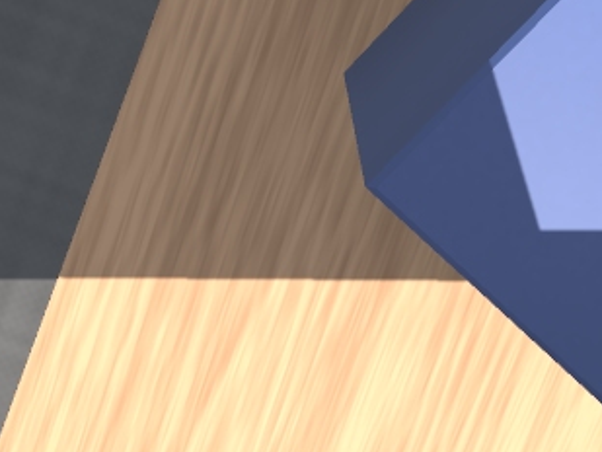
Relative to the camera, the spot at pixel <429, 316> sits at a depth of 5.6 inches.
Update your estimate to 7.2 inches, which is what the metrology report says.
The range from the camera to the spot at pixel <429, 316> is 7.2 inches.
